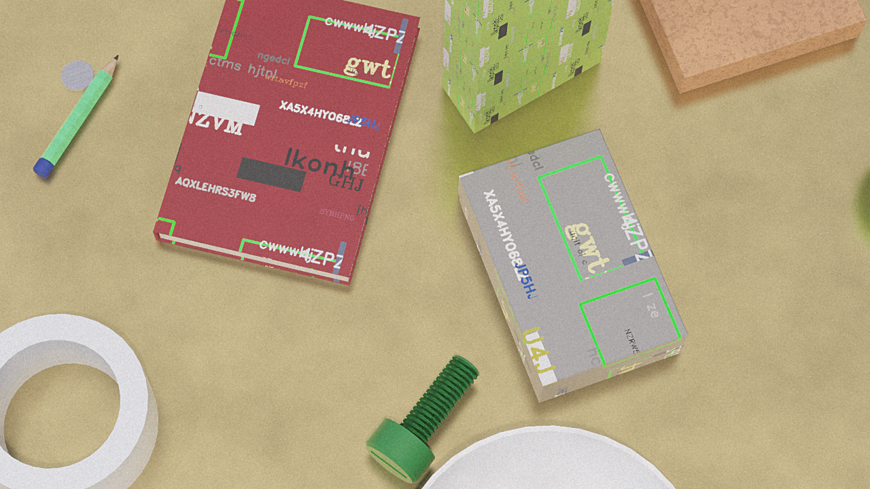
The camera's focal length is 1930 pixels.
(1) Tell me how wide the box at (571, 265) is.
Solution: Maybe 9.5 centimetres.
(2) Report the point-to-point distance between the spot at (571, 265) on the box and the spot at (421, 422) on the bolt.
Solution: 12.9 centimetres or so.
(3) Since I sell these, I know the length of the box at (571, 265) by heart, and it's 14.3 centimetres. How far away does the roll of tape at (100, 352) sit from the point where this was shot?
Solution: Depth: 110.4 centimetres.
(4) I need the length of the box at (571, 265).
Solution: According to the information above, 14.3 centimetres.
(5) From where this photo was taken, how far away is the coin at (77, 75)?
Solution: 121.4 centimetres.
